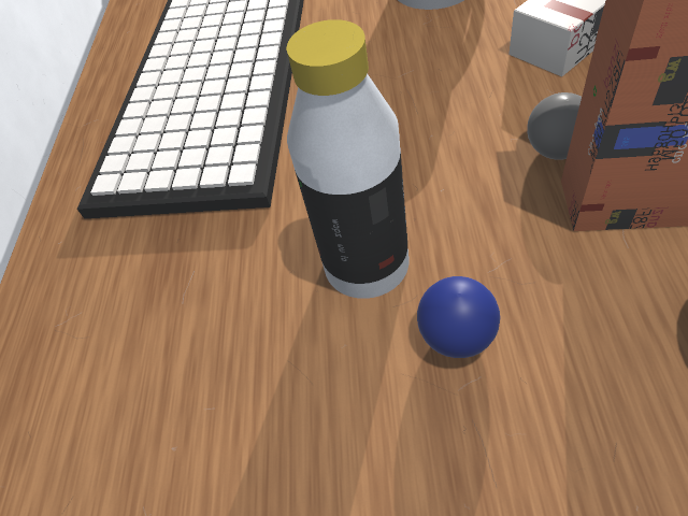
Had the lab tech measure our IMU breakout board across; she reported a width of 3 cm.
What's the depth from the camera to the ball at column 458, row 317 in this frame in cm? 25.1
